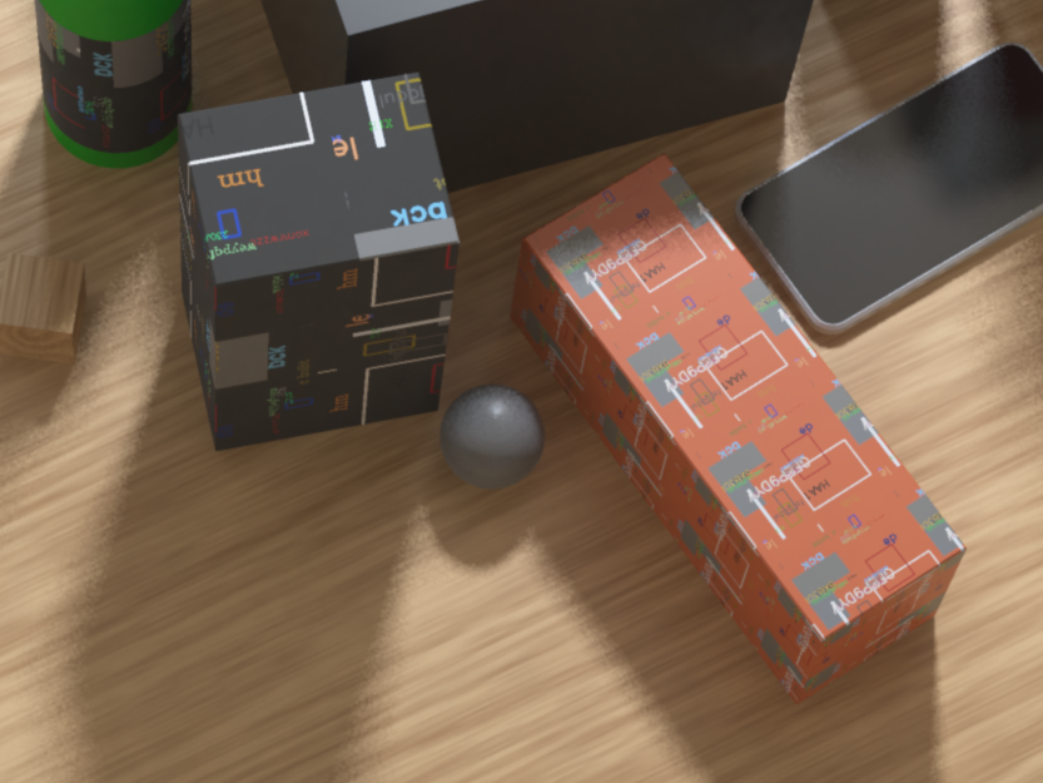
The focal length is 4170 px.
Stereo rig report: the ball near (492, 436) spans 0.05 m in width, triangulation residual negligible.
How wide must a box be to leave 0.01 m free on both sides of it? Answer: 0.07 m
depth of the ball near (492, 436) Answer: About 2 m
